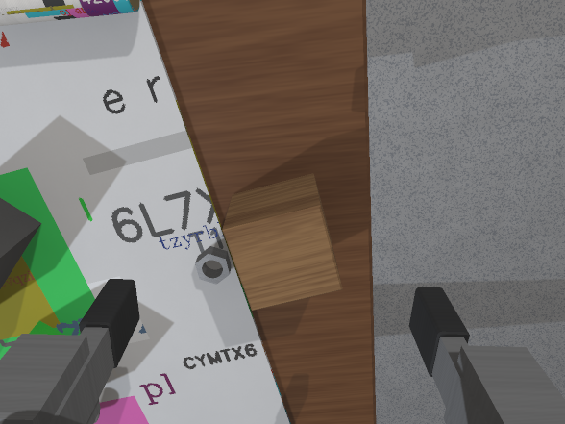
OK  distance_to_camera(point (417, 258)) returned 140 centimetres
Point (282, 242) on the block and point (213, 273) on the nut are 8 centimetres apart.
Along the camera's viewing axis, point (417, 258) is 140 centimetres out.
